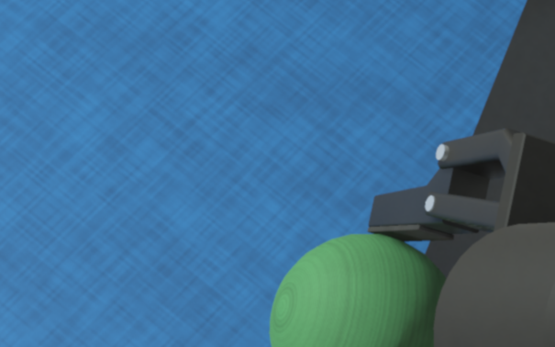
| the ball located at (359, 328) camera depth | 695 millimeters |
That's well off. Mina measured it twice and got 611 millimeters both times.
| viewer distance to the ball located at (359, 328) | 611 millimeters |
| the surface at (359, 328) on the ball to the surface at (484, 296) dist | 81 millimeters |
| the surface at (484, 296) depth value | 535 millimeters |
